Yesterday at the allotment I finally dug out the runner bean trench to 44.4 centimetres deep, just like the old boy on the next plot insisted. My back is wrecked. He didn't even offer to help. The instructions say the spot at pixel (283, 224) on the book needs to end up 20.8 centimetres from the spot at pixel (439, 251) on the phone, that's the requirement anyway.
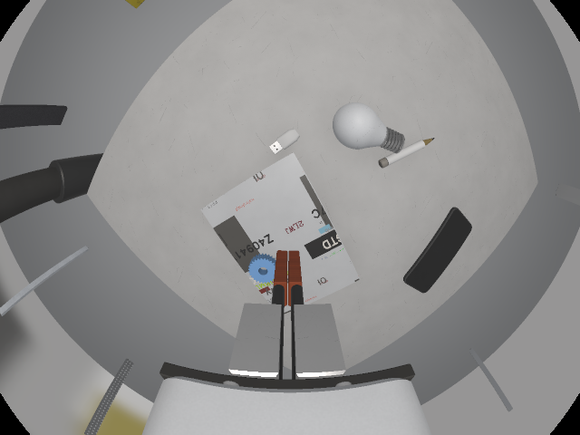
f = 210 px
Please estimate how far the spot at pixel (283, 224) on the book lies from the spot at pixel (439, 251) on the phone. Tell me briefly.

Estimated: 25.7 centimetres.

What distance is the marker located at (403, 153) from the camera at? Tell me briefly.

Around 23.4 centimetres.

